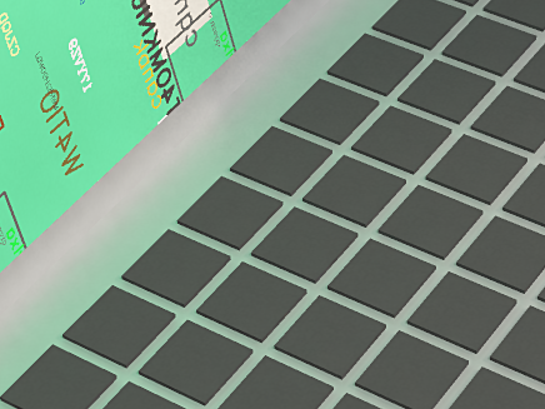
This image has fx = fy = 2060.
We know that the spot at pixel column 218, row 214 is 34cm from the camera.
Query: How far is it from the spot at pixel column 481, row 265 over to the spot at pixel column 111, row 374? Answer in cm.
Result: Straight line: 6.1cm.
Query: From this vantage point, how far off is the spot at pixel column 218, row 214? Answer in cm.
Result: 34cm, going by the figure you gave.
